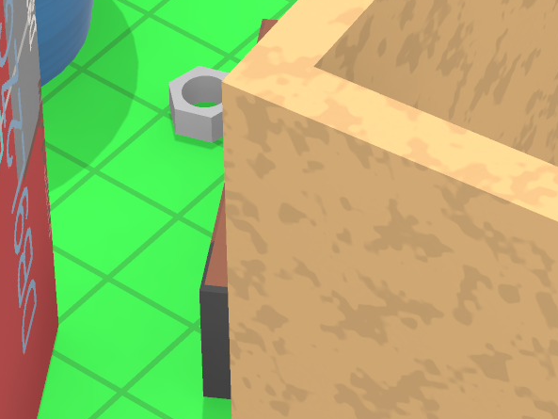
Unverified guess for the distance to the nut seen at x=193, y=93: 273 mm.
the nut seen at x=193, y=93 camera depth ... 746 mm.
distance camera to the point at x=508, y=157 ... 419 mm.
